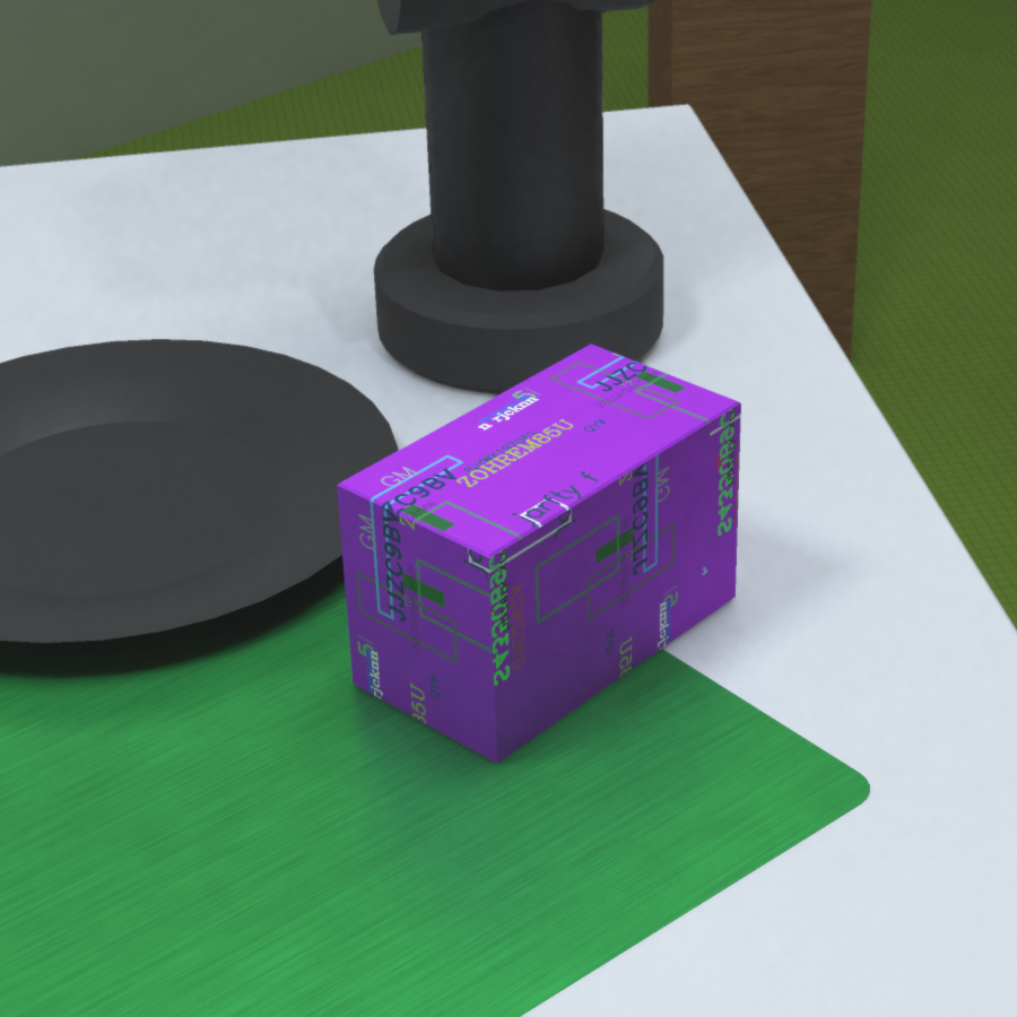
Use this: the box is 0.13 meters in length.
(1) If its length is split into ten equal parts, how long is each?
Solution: 0.013 meters
